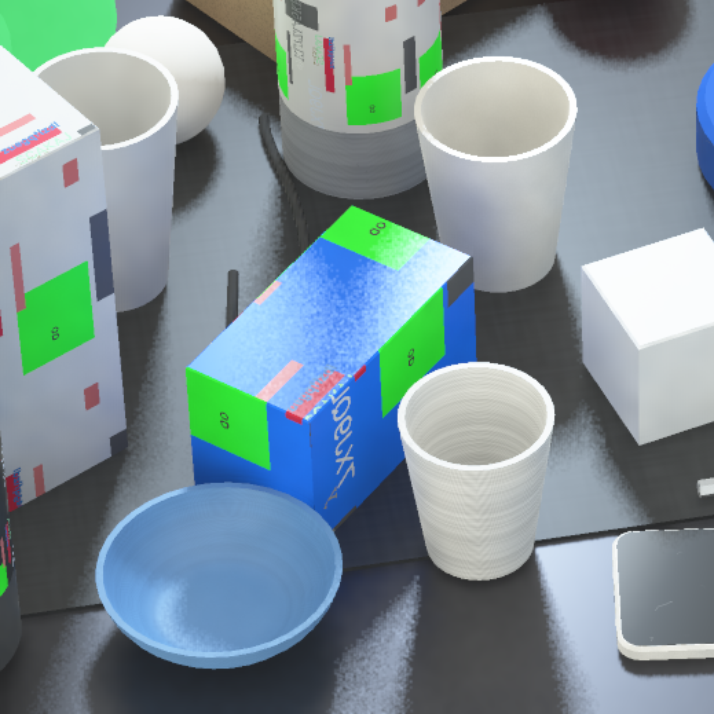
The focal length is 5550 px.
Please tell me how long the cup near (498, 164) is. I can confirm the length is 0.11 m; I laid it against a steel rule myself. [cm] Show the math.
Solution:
Actual size ≈ 11.0 cm (your figure)
Answer: 11.0 cm
